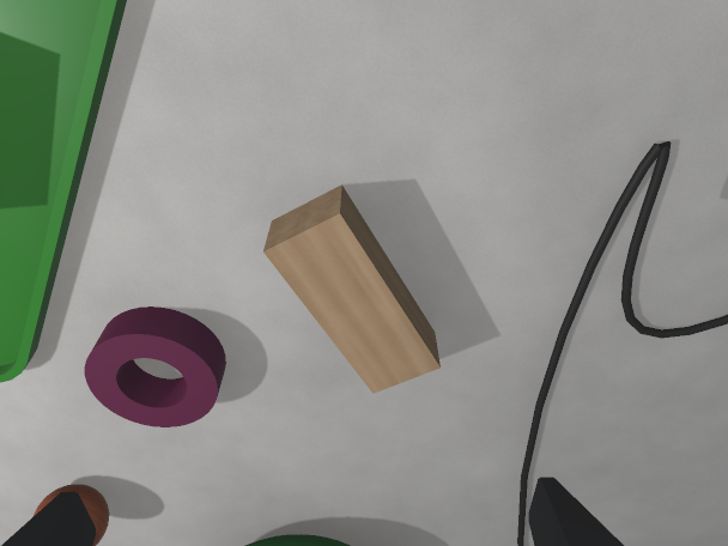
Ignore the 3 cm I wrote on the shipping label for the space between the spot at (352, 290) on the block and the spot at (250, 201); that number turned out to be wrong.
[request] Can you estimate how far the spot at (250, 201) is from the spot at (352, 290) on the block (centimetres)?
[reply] 5.4
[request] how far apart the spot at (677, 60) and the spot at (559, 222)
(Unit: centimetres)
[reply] 6.9
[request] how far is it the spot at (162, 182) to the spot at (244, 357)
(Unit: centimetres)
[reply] 9.5
